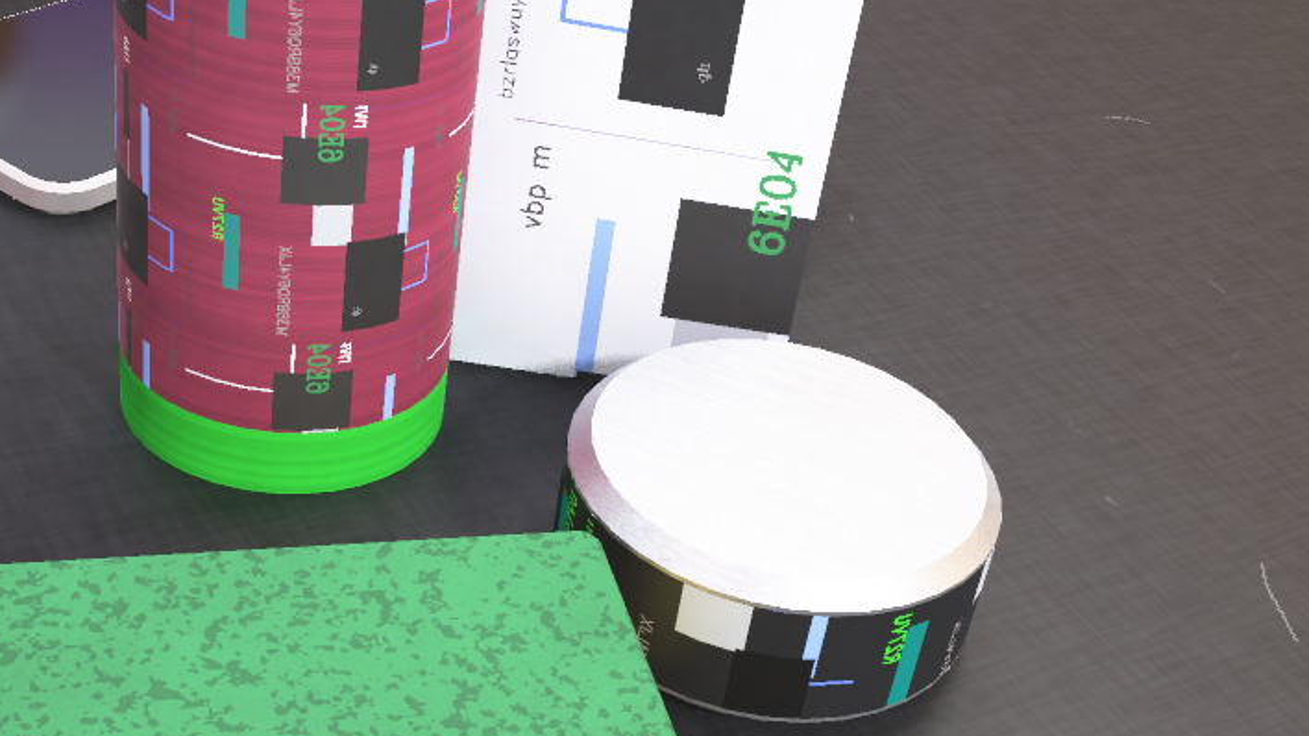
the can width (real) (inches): 3.2
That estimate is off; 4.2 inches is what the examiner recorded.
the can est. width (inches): 4.2
